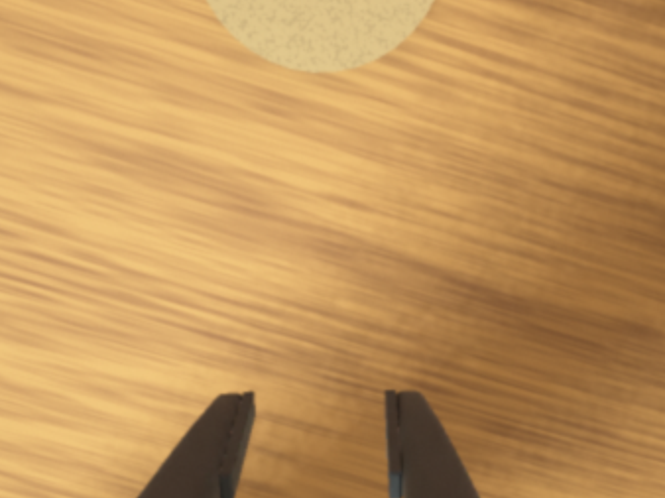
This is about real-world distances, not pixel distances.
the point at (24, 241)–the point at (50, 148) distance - 44 mm.
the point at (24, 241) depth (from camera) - 380 mm.
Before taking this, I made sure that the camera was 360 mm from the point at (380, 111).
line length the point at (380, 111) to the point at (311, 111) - 29 mm.
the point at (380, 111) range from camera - 360 mm.
